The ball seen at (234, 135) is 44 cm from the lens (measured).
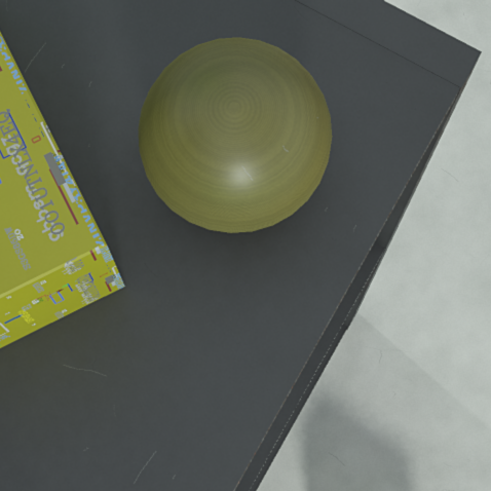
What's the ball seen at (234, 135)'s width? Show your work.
Distance from the camera = 44.0 cm (your figure)
Edges: (143, 162), (327, 107)
Size in pixels = sqrt((327 - 143)**2 + (162 - 107)**2) = 192 px
Focal length ~ 1480 px
Actual size = distance from the camera * size in pixels / focal length = 44.0 * 192 / 1480 = 5.7 cm
